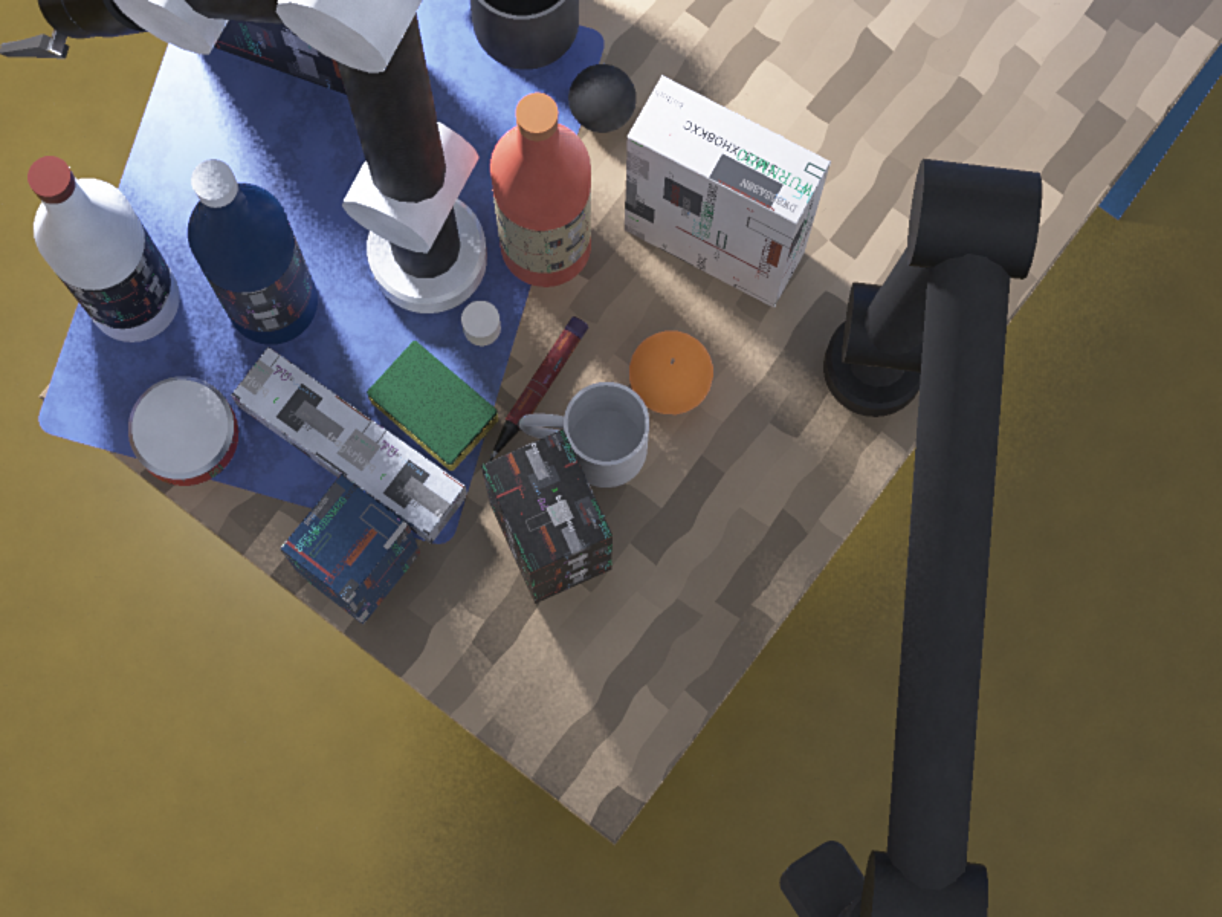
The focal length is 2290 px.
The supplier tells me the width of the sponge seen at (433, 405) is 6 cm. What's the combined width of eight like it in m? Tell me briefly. That comes to 0.48 m.
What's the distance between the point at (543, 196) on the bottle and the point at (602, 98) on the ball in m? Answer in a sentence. Between the point at (543, 196) on the bottle and the point at (602, 98) on the ball, the distance is 0.2 m.
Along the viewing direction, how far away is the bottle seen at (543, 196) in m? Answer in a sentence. The distance between the lens and the bottle seen at (543, 196) is 1.65 m.
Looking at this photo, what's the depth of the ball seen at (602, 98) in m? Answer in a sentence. The ball seen at (602, 98) has a depth from the camera of 1.82 m.
